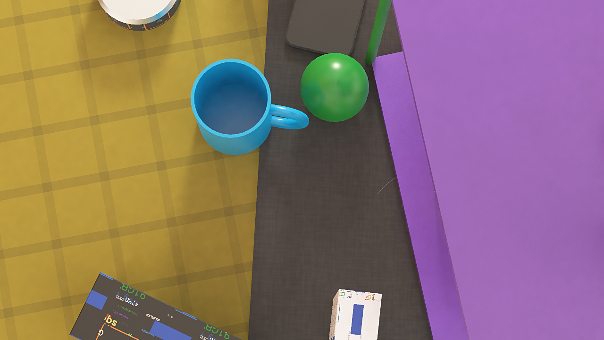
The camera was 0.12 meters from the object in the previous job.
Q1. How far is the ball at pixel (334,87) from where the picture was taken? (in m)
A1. 1.34 meters

